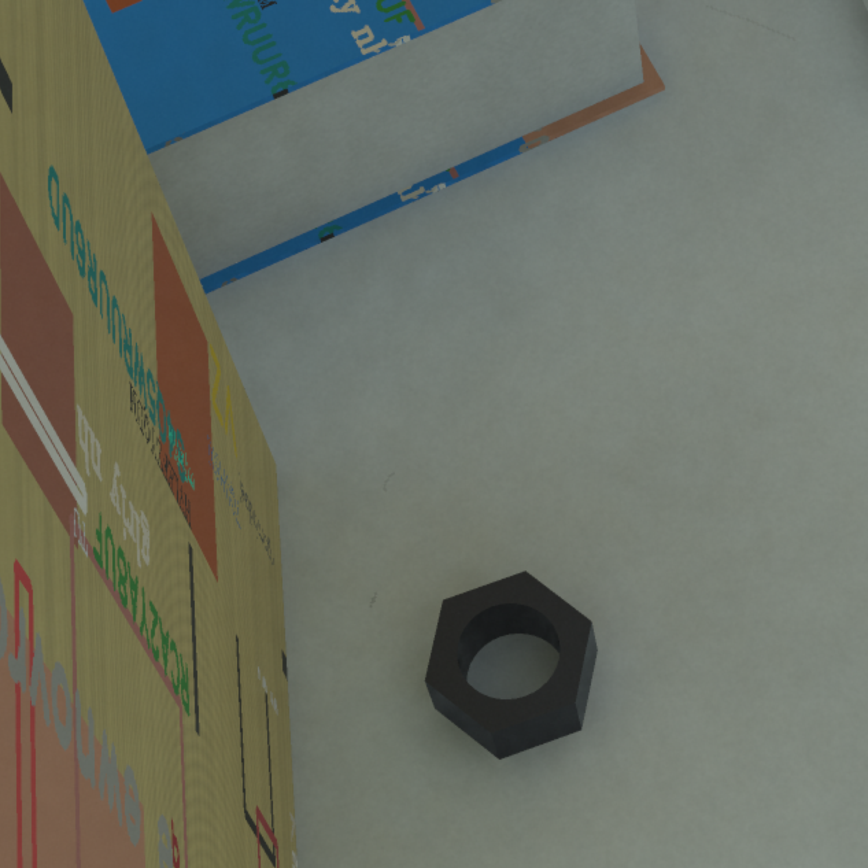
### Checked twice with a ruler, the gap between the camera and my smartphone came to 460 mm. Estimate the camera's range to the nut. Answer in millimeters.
305 mm.

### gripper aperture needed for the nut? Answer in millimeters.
18 mm.

